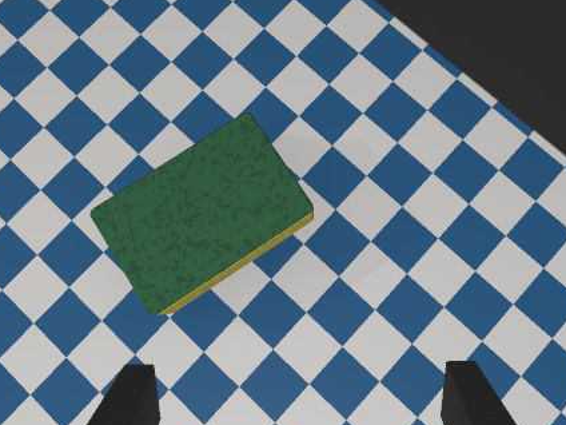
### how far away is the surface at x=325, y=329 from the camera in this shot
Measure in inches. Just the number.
12.7

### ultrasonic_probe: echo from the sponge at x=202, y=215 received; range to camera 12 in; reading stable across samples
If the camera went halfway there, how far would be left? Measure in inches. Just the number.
6

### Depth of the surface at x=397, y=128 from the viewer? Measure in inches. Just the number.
13.7

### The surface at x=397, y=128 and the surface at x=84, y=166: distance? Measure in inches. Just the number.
8.3

